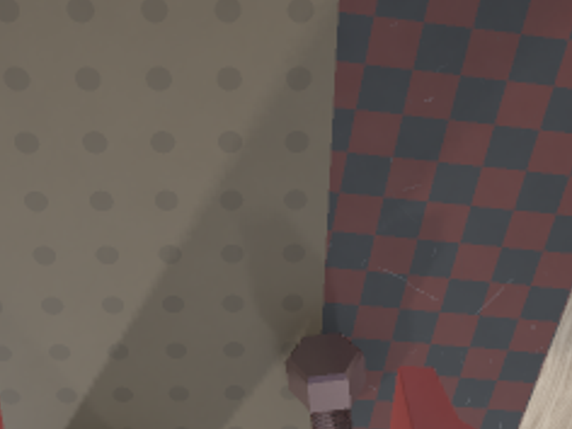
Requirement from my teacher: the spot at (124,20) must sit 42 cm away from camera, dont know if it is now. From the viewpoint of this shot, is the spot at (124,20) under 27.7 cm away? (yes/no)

Yes.

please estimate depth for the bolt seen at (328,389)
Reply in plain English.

The camera sees the bolt seen at (328,389) at a depth of 27.1 cm.

